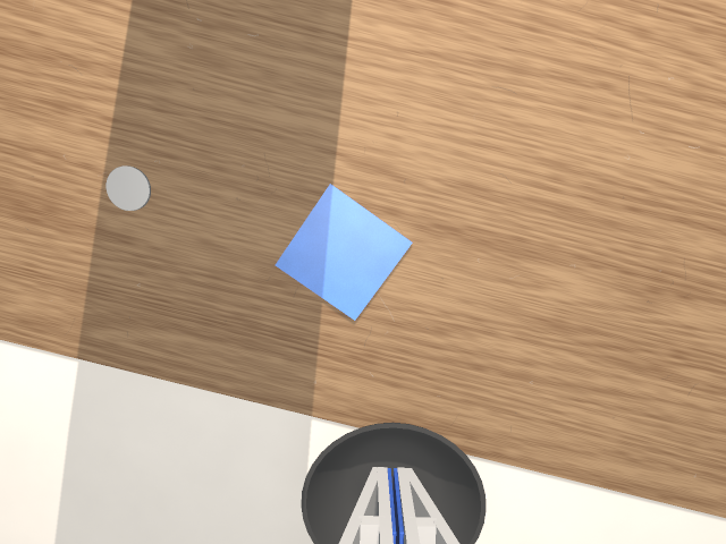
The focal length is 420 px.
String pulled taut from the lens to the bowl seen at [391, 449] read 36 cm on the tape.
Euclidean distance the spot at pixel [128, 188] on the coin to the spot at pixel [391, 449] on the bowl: 30 cm
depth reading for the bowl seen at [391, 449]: 36 cm
